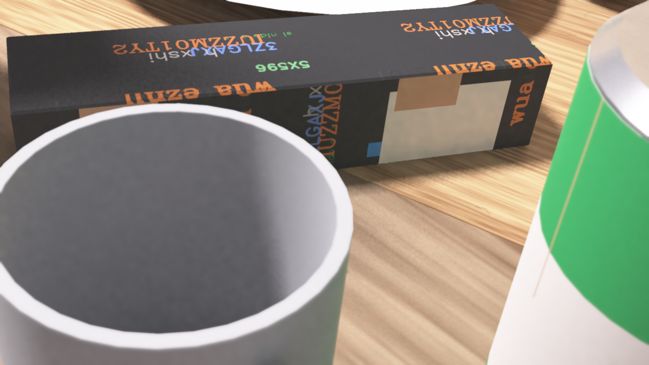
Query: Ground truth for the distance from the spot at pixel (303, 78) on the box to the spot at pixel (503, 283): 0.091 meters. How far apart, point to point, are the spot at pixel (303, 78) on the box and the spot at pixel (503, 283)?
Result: It comes to 0.091 meters.
